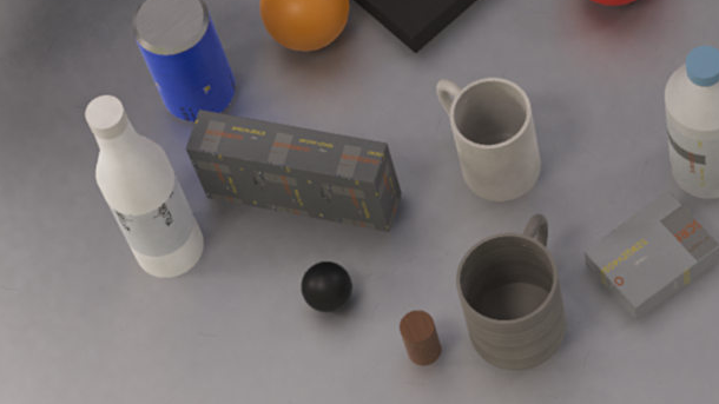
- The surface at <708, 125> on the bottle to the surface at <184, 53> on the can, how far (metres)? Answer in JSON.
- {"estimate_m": 0.44}
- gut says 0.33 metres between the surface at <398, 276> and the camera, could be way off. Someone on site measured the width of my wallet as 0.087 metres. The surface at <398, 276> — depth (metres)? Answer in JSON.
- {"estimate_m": 2.12}
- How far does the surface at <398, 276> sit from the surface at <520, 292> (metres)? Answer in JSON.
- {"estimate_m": 0.11}
